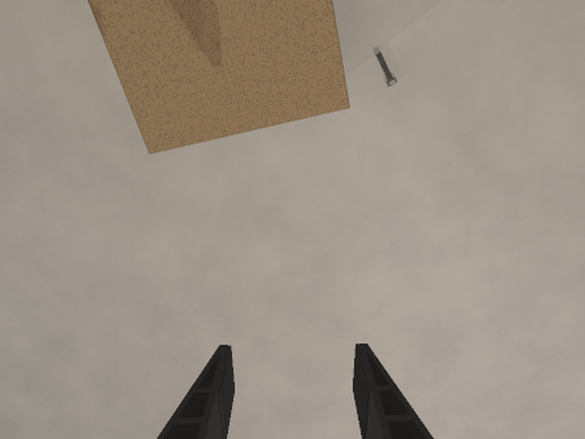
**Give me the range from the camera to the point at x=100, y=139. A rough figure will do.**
I'd say 29 cm.

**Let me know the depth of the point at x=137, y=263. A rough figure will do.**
It's roughly 34 cm from the lens.

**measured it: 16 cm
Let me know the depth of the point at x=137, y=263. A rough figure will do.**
The camera is 16 cm from the point at x=137, y=263.

